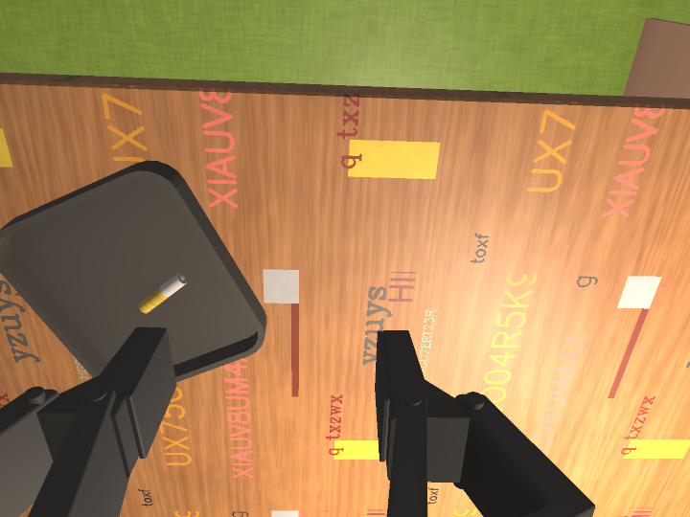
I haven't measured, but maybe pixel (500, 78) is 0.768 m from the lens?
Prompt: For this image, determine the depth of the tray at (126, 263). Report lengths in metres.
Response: Approx. 0.41 m.

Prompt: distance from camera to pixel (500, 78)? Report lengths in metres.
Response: Approx. 1.053 m.

